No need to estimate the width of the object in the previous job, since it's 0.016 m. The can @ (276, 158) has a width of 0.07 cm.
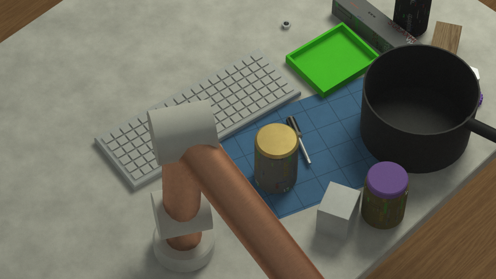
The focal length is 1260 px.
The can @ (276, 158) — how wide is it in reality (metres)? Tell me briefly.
I think there's been a mix-up: it looks like 0.07 m, not 0.07 cm.
